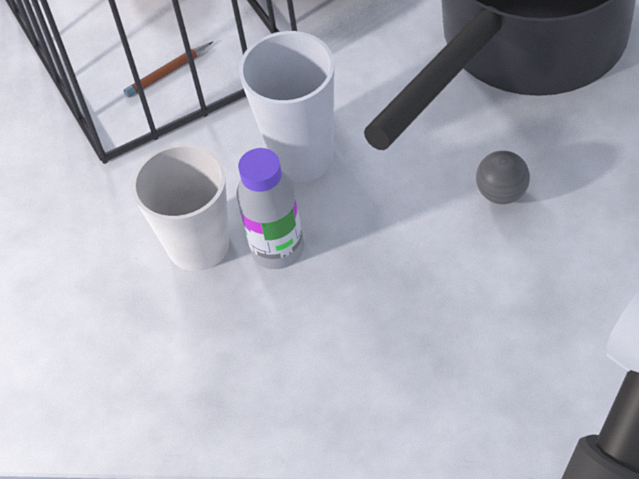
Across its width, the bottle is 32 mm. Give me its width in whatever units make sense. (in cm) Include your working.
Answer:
Real size ≈ 3.2 cm (your figure)
There's nothing to calculate: the width is 3.2 cm.
